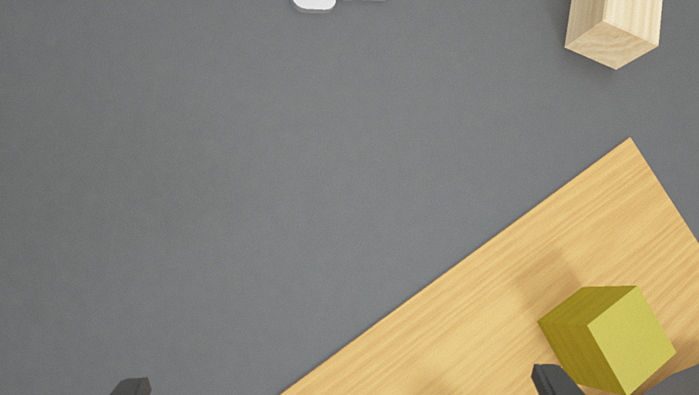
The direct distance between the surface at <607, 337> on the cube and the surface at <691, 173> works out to 0.14 m.
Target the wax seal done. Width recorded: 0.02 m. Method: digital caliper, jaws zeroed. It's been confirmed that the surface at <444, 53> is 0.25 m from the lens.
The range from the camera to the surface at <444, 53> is 0.25 m.
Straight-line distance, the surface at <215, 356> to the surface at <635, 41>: 0.26 m.
